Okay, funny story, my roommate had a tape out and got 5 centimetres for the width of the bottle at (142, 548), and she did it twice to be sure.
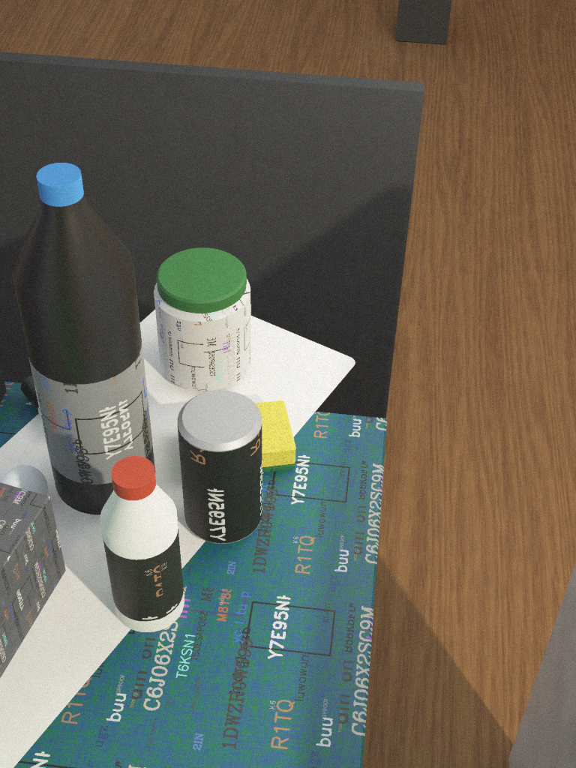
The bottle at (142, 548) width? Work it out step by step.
True size ≈ 5.0 cm (as stated)
Answer: 5.0 cm
